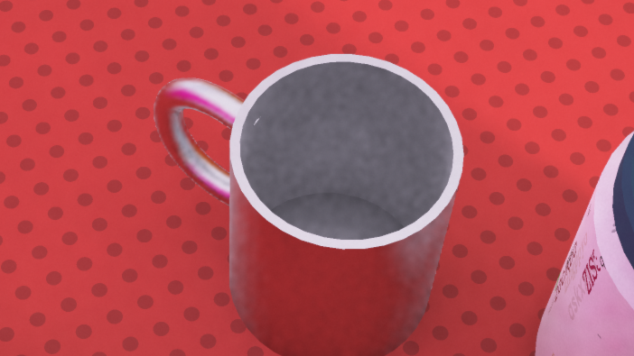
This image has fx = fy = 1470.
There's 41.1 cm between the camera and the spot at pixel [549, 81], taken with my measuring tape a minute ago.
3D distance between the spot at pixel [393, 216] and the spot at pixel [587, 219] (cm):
7.8
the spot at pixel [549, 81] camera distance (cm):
41.1
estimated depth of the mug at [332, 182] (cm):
38
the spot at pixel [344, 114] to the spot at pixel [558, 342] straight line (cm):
7.3
